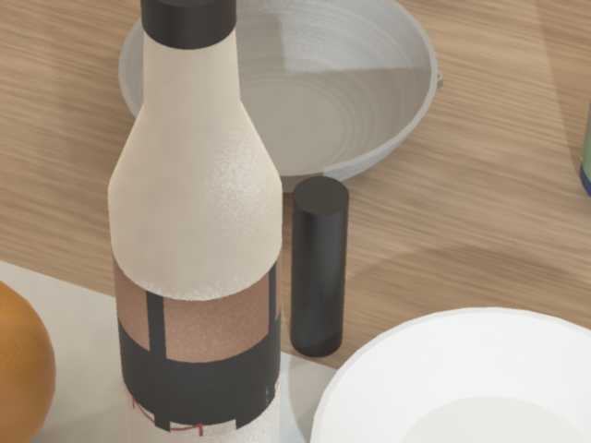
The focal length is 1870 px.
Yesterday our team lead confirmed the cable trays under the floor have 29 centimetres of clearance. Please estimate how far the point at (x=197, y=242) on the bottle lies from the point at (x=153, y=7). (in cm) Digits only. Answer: 8.8
